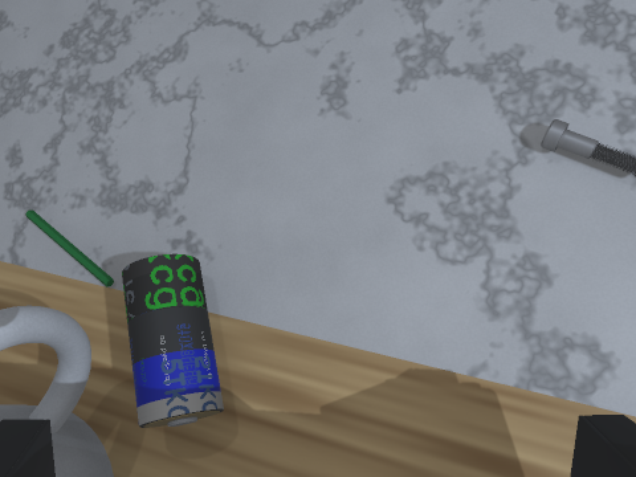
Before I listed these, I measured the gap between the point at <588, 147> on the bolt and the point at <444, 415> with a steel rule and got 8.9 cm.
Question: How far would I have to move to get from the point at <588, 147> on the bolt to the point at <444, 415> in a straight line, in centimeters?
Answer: 8.9 cm

